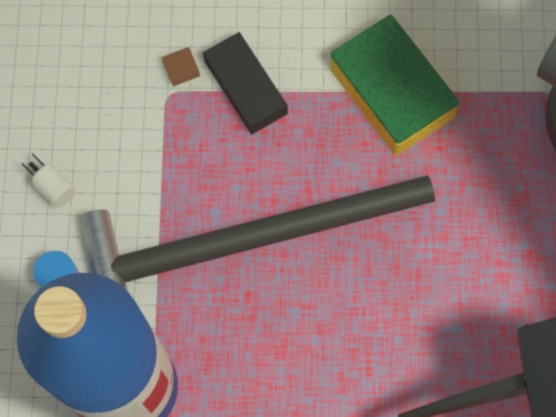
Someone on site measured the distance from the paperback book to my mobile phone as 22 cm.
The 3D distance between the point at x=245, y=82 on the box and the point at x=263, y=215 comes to 12.2 cm.
